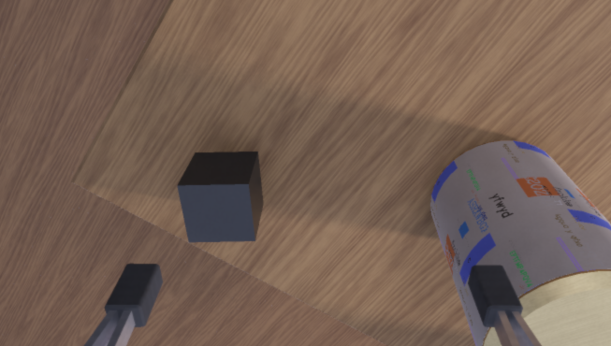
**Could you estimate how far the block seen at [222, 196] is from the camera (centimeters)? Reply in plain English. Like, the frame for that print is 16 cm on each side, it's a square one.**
23.2 cm or so.

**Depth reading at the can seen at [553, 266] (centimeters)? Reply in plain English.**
The depth is 16.2 cm.

